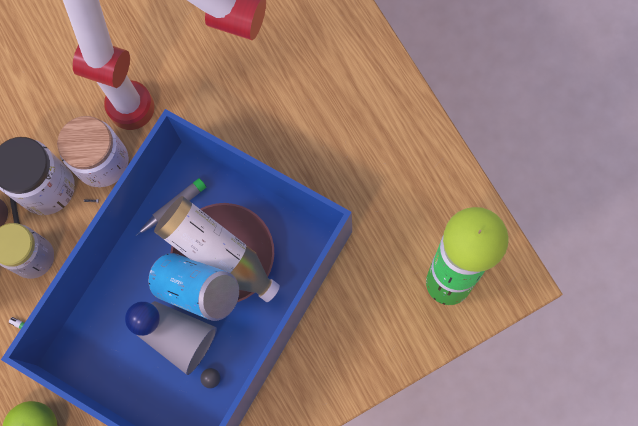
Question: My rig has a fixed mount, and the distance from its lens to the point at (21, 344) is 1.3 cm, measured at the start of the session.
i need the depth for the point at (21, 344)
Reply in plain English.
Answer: That 1.3 cm doesn't fit this picture. I'd estimate 1.29 m.

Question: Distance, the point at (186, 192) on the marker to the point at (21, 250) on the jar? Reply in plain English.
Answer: approx 0.24 m

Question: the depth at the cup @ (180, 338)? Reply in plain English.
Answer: 1.32 m from the camera.

